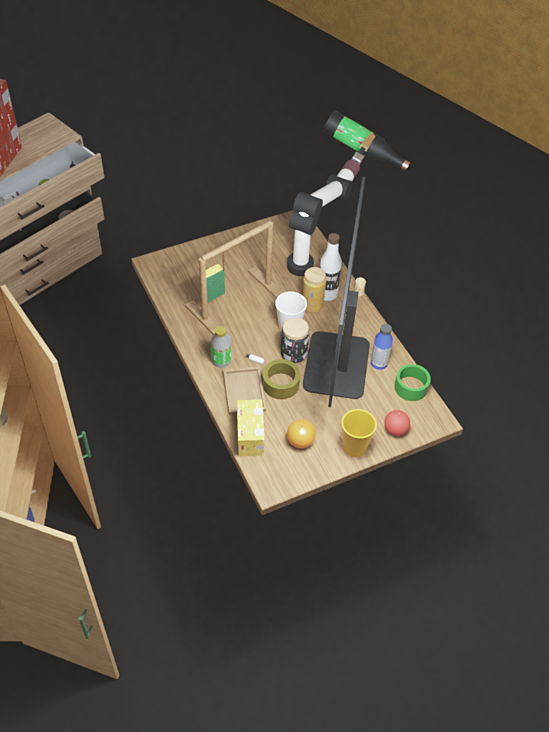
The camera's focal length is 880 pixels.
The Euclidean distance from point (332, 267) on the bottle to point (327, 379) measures 0.33 m.
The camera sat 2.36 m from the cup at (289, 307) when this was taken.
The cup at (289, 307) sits 2.36 m from the camera.
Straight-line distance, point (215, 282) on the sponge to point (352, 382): 0.44 m.
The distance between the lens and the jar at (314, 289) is 2.33 m.
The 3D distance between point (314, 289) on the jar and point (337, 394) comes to 0.3 m.
